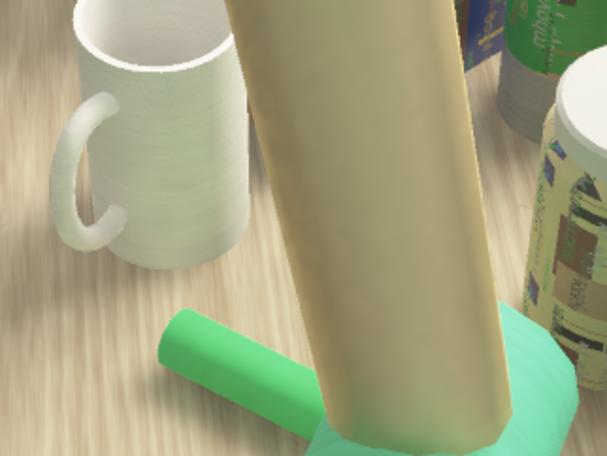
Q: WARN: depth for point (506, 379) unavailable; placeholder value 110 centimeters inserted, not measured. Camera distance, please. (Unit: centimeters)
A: 54 centimeters.
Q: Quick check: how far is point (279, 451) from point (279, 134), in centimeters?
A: 30 centimeters.
